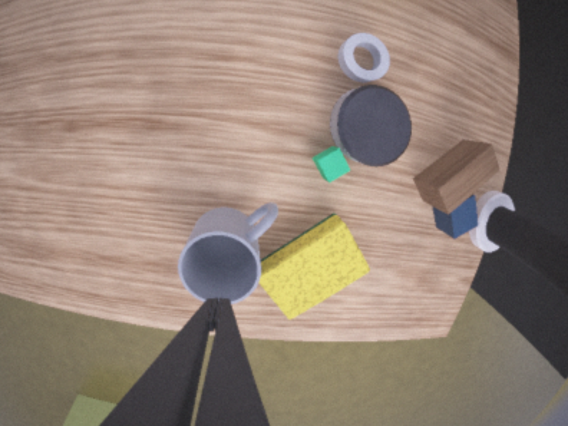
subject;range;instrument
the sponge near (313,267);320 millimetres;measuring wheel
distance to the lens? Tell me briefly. It's 320 millimetres away.
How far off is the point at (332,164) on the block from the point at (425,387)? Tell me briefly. Straight line: 1874 millimetres.
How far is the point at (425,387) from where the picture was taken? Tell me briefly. The camera is 1475 millimetres from the point at (425,387).
